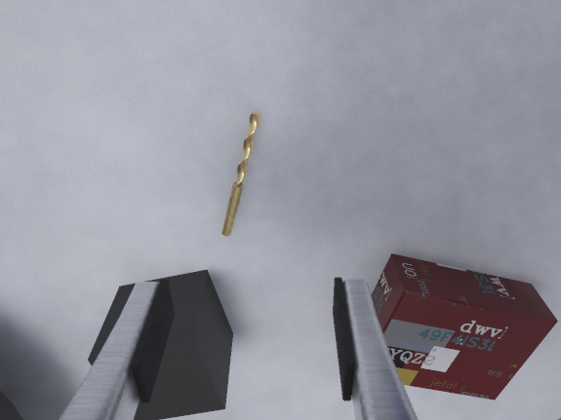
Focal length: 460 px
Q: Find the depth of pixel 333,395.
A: 24 cm
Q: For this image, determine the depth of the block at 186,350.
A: 16 cm
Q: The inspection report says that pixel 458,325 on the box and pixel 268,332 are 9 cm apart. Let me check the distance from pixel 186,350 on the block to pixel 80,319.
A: 8 cm
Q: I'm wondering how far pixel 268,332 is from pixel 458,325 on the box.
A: 9 cm
